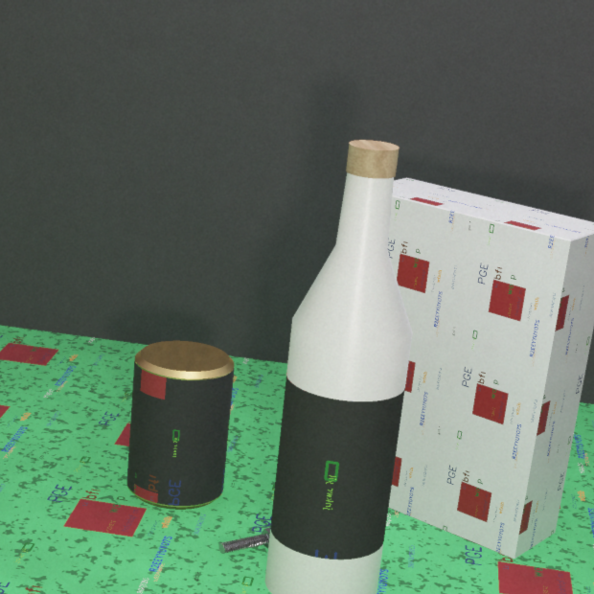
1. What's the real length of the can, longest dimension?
~12.6 cm
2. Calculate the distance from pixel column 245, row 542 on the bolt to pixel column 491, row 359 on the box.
~21.5 cm
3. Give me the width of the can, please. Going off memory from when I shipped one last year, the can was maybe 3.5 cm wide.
~7.2 cm
